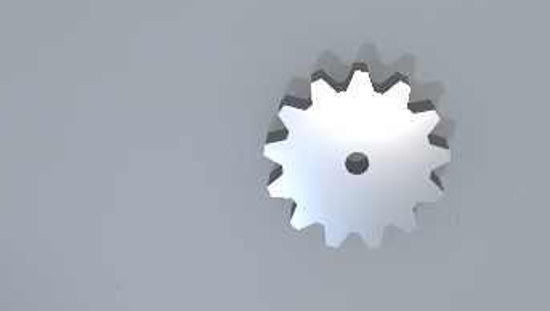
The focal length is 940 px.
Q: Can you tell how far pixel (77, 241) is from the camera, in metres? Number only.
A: 0.291
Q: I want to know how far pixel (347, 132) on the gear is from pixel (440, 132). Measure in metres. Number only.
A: 0.03
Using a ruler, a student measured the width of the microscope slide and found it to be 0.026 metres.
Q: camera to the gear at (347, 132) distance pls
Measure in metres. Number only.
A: 0.263
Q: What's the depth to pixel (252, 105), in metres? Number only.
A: 0.275
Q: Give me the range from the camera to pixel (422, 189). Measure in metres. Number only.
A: 0.267
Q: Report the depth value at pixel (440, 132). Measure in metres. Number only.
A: 0.275
